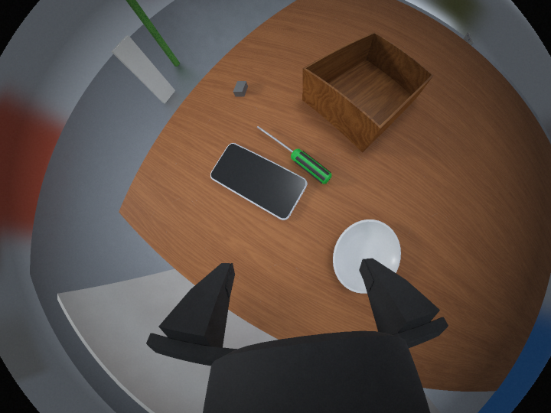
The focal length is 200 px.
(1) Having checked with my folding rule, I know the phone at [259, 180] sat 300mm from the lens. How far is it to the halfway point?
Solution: 150mm.
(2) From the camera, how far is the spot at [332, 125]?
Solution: 309mm.
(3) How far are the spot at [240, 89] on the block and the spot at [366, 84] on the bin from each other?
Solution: 251mm.
